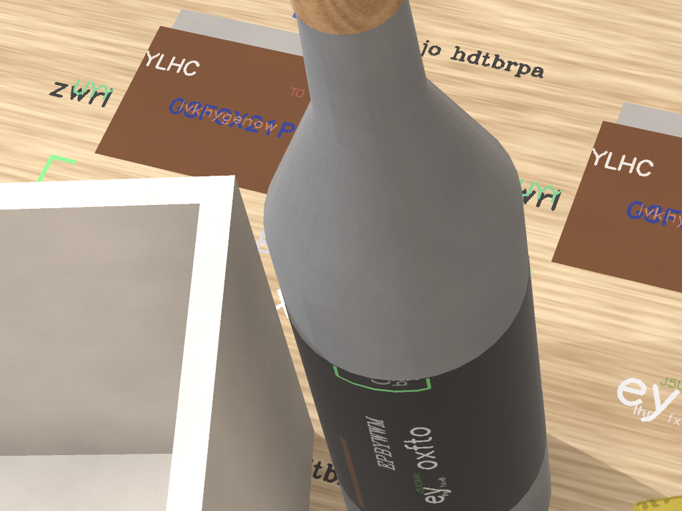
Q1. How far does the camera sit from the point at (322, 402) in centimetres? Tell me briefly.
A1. The point at (322, 402) sits about 63.3 cm away.

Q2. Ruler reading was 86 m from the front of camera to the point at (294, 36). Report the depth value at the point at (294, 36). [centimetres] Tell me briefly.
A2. That 86 m doesn't fit this picture. I'd estimate 86.1 cm.

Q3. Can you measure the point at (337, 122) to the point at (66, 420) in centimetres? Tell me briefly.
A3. It comes to 25.4 cm.

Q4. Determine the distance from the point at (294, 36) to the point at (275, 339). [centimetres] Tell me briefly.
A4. The distance is about 22.2 cm.

